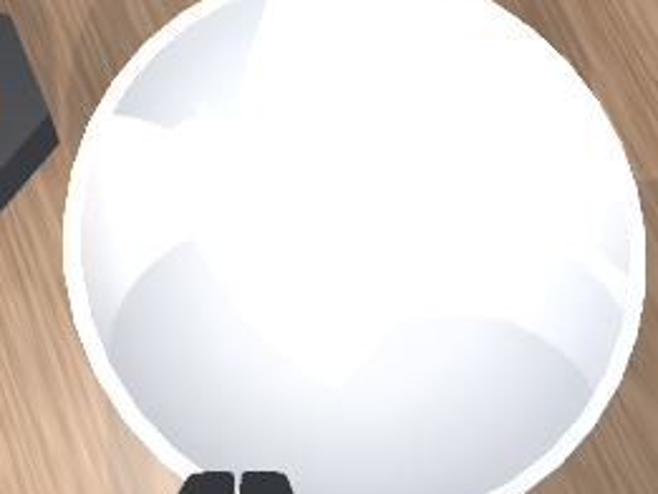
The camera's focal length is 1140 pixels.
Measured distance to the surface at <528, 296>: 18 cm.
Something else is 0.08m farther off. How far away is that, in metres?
0.26m.
